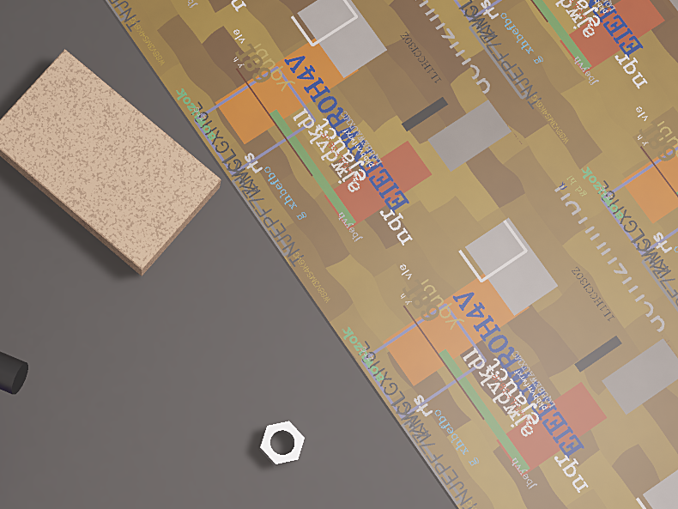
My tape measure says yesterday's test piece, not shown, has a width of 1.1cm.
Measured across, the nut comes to 2.6cm.
